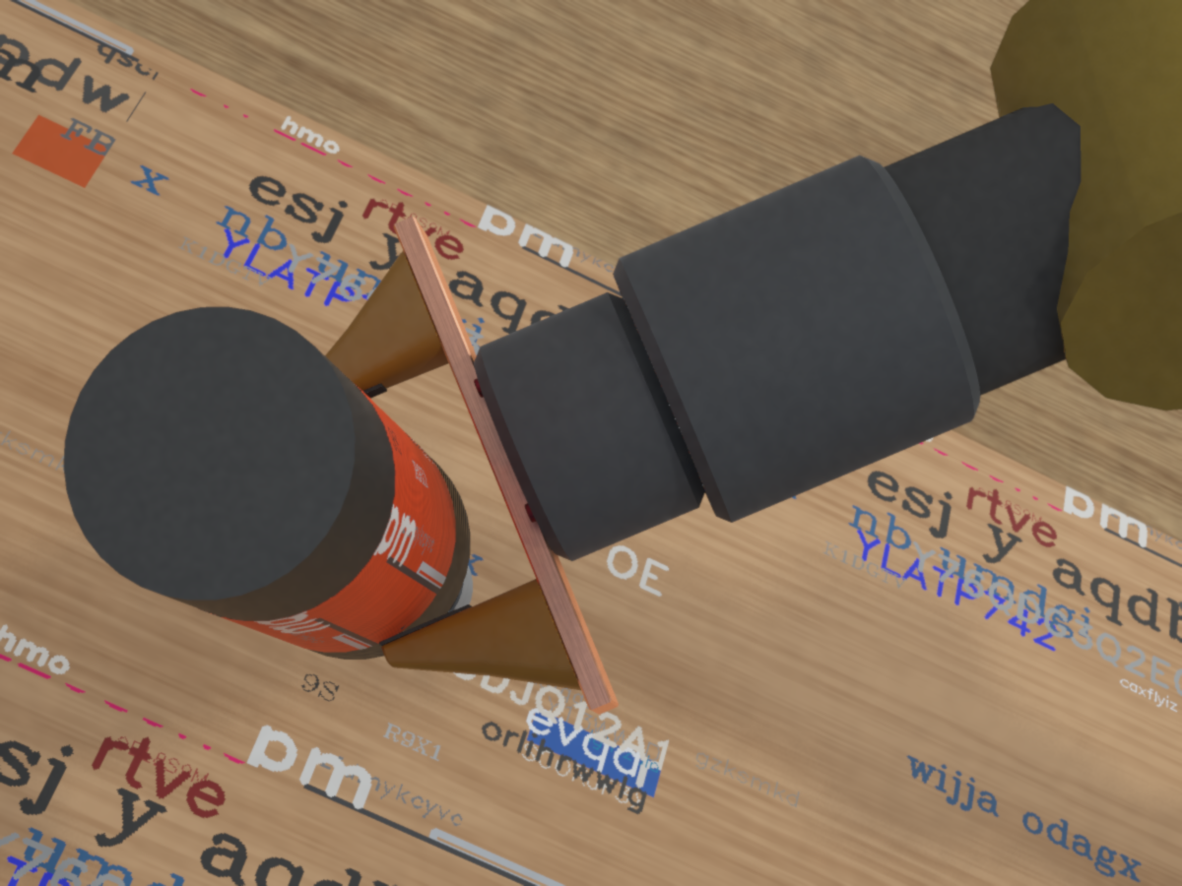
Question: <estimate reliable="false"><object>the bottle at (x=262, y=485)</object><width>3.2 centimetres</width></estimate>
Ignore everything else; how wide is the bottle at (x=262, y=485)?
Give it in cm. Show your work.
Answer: Depth ≈ 43.9 cm
Endpoints: (174, 599), (367, 396)
Size in the image = √((367 - 174)² + (599 - 396)²) = 280 px
Focal length ≈ 2160 px
Physical size = depth × size in the image / focal length = 43.9 × 280 / 2160 = 5.7 cm
